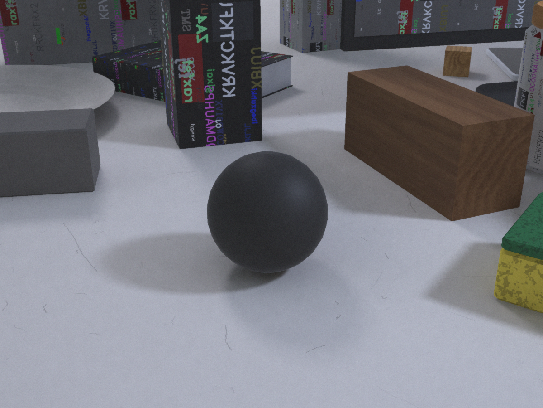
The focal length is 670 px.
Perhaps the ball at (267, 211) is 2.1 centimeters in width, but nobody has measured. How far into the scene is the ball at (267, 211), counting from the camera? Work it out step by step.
True span: about 6.4 cm
Endpoints: (215, 180), (318, 242)
Span in pixels = sqrt((318 - 215)^2 + (242 - 180)^2) = 120 px
Depth = focal length * true span / span in pixels = 670 * 6.4 / 120 = 35.7 cm
